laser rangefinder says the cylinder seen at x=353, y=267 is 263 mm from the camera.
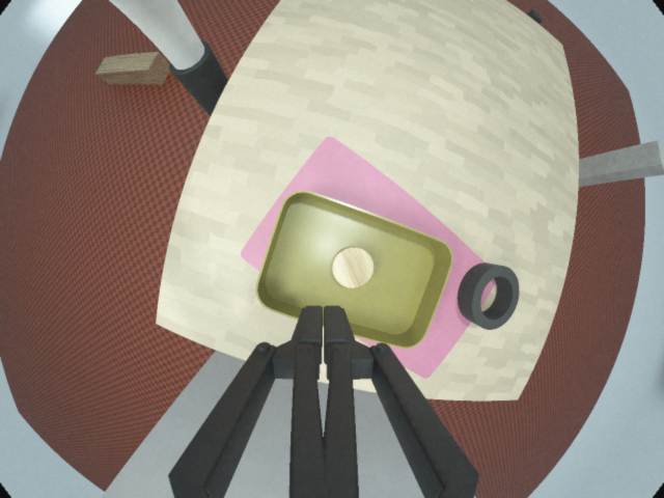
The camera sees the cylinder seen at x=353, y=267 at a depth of 263 mm.
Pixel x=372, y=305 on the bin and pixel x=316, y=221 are 114 mm apart.
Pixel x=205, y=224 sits 267 mm from the camera.
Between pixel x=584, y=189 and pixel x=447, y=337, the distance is 1804 mm.
